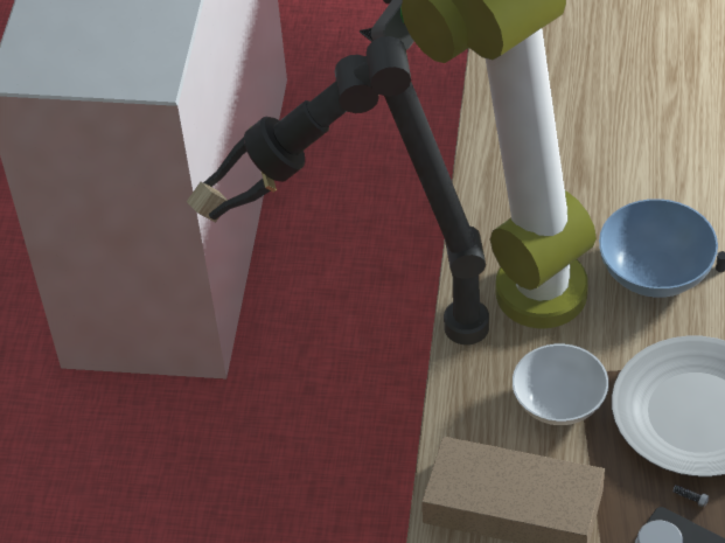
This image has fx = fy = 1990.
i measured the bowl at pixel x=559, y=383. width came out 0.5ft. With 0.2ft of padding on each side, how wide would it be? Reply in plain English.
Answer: Going by the figure you gave, it's 0.9ft.
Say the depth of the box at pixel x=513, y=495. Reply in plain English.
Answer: 10ft from the camera.
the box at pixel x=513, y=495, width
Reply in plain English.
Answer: 0.5ft wide.
